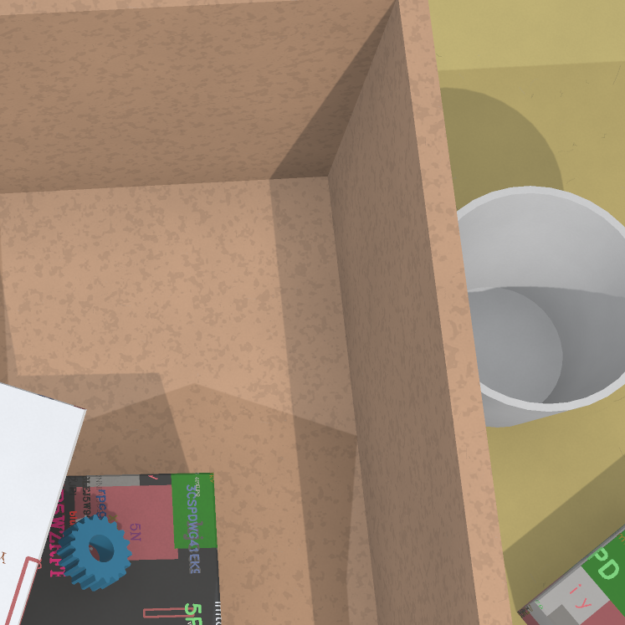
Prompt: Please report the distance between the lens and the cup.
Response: about 76.5 cm

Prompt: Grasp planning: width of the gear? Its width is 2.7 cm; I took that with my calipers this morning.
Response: 2.7 cm

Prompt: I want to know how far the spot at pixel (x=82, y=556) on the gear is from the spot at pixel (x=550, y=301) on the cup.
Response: about 24.2 cm

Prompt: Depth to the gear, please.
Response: about 65.2 cm

